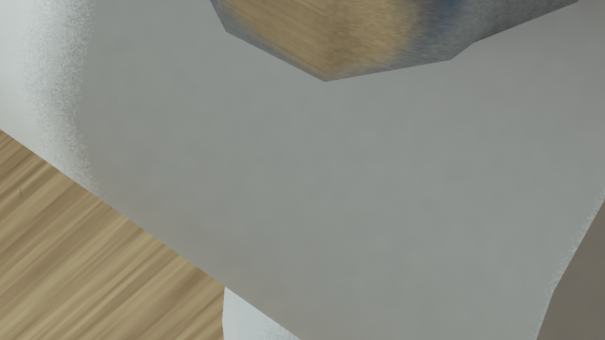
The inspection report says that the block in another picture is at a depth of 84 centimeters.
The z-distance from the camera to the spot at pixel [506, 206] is 31.1 centimeters.
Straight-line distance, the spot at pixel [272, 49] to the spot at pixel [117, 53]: 3.1 centimeters.
